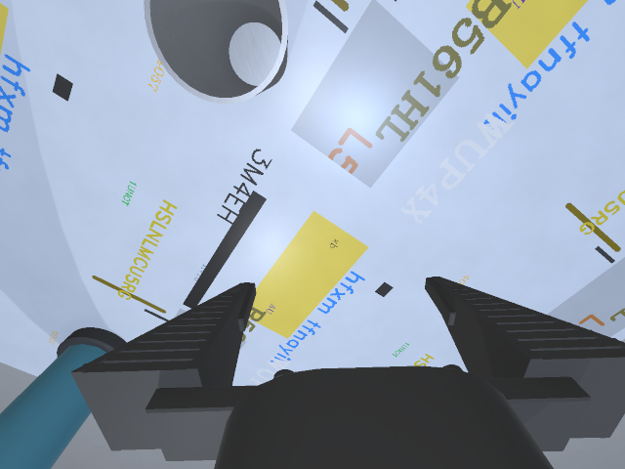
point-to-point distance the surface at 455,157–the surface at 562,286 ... 0.21 metres
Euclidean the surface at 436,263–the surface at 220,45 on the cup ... 0.29 metres
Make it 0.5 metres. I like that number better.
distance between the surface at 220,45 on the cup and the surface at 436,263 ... 0.29 metres
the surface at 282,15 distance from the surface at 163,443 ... 0.18 metres
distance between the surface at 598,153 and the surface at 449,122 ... 0.15 metres
